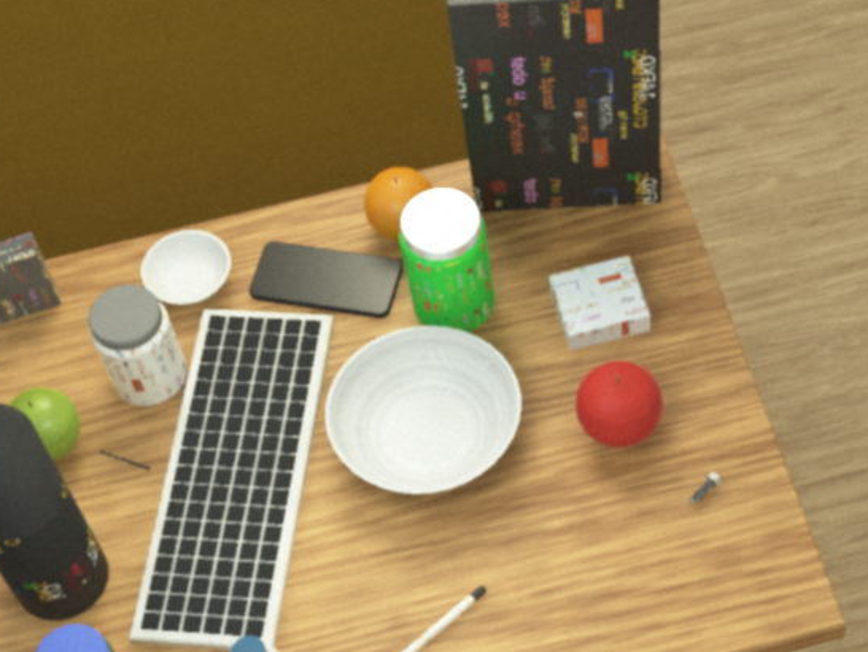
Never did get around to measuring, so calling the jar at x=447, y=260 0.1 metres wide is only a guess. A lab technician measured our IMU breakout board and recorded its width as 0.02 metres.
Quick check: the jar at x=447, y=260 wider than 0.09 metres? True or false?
false
